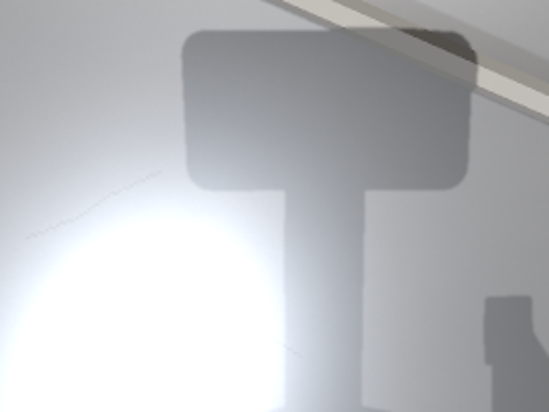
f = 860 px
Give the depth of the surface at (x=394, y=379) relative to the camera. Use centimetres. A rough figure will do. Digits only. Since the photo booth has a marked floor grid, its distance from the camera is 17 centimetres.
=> 17
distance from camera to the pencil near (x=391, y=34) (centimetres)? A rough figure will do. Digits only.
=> 14
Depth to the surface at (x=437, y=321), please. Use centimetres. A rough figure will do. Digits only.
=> 16
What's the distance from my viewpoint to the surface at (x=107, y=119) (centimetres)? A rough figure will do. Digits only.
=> 15
